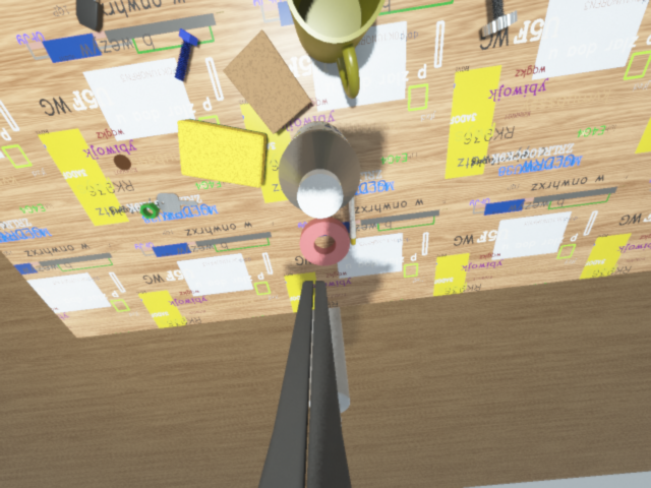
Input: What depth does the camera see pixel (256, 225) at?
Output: 0.367 metres
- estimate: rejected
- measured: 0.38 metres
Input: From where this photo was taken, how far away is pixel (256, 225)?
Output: 0.38 metres
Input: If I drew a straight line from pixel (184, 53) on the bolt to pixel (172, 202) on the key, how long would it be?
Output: 0.18 metres
